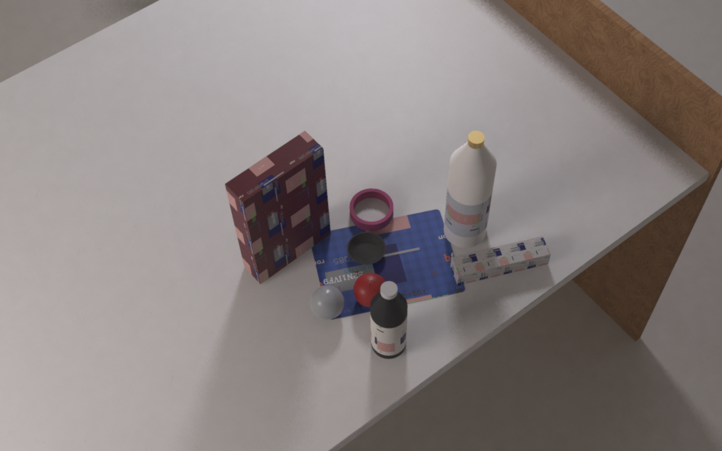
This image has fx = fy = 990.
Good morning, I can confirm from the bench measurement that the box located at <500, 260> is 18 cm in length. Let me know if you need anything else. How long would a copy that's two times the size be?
Going by the figure you gave, it's 36 cm.

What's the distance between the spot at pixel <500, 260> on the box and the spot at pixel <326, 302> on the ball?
I get 32 cm.

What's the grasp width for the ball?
6 cm wide.

